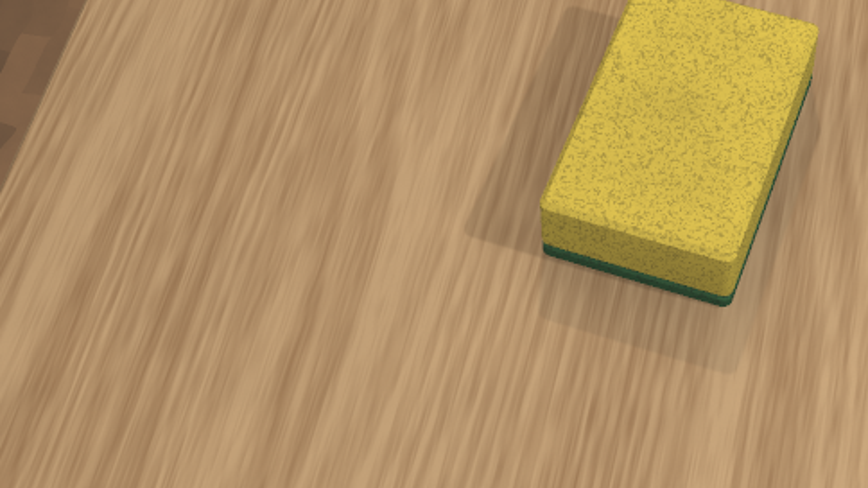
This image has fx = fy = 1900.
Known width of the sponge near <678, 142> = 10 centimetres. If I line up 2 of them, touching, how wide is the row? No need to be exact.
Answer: 20 centimetres
